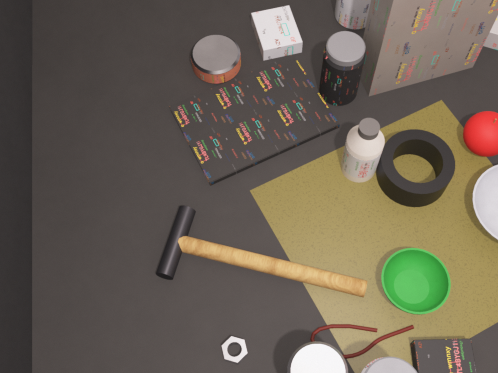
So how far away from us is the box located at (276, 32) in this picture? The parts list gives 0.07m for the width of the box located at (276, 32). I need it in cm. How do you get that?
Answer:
Actual span: about 7.0 cm (given)
Edges: (255, 37), (297, 28)
Span in pixels = sqrt((297 - 255)^2 + (37 - 28)^2) = 43 px
Focal length: about 630 px
Depth = focal length * actual span / span in pixels = 630 * 7.0 / 43 = 102.6 cm
